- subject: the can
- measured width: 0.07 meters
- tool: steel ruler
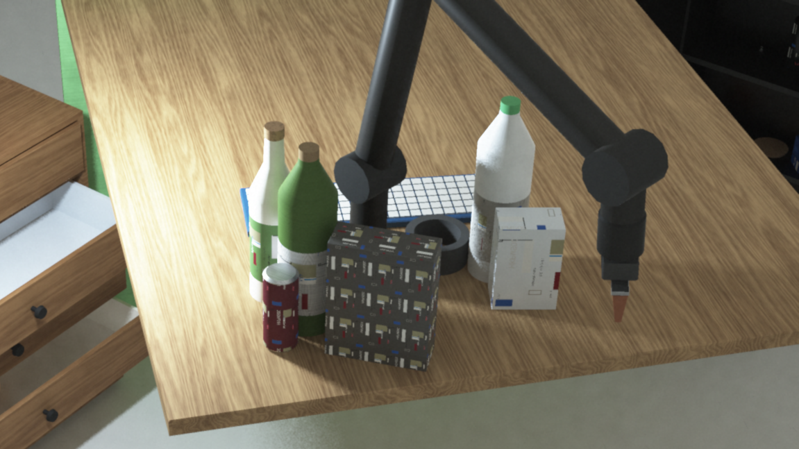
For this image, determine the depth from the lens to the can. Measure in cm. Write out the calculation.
True span = 7.0 cm, as given
Edge pixels: (263, 307), (298, 307)
Span in pixels = 298 - 263 = 35 px
Focal length ≈ 1670 px
Depth = focal length × true span / span in pixels = 1670 × 7.0 / 35 = 334.0 cm
